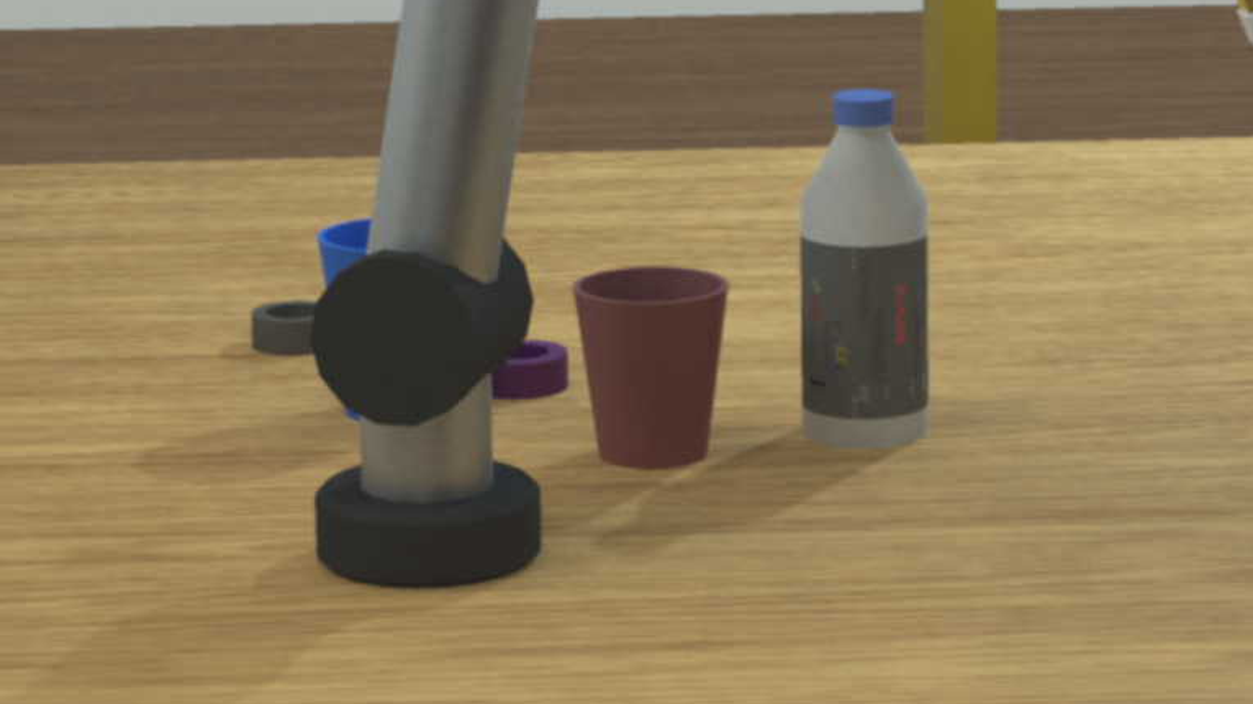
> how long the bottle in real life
0.18m
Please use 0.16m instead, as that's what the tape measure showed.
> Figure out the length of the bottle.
0.16m
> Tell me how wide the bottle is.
0.06m
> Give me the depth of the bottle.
2.02m
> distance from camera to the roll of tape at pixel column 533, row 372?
2.12m
